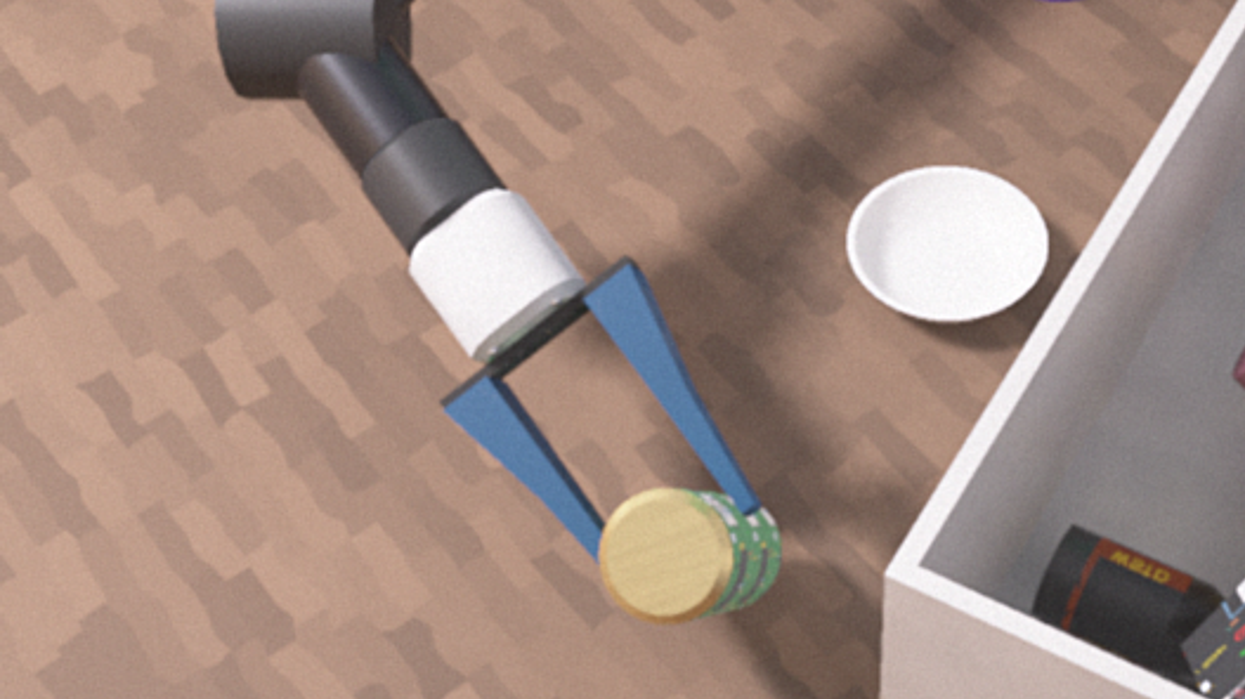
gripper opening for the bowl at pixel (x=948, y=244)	10 cm.
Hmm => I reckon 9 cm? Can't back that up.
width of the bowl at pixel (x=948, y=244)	10 cm.
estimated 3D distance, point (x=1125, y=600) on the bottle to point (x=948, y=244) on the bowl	25 cm.
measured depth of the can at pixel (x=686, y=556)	67 cm.
